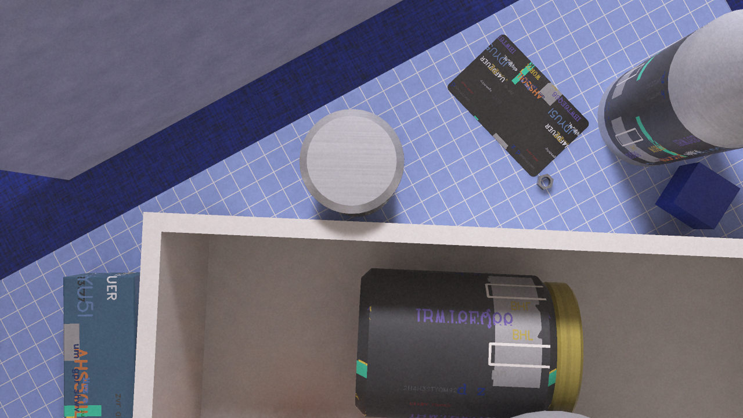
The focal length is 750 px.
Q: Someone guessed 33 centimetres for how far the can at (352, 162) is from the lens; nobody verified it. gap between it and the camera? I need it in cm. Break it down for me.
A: Physical size ≈ 5.2 cm
Edges: (305, 138), (398, 184)
Size in pixels = √((398 - 305)² + (184 - 138)²) = 104 px
Distance from the camera = focal length · physical size / size in pixels = 750 · 5.2 / 104 = 37.5 cm
